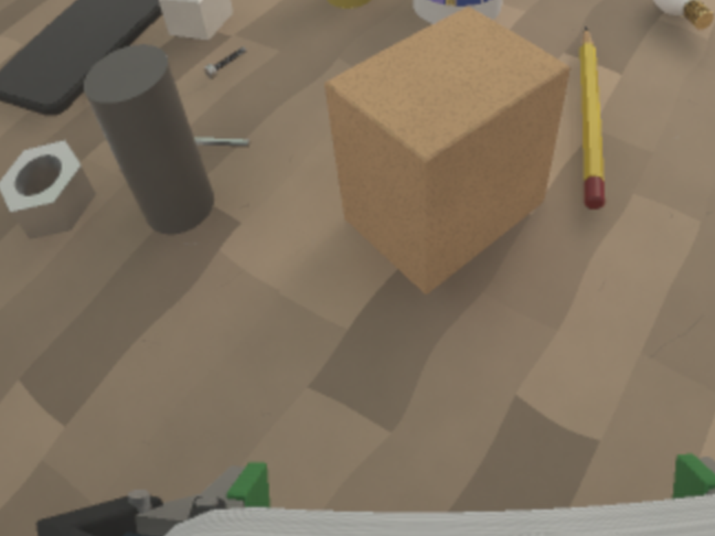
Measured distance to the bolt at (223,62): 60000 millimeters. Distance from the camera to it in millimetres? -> I think there's been a mix-up: it looks like 336 millimeters, not 60000 millimeters.
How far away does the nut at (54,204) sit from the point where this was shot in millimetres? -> approx. 270 millimeters
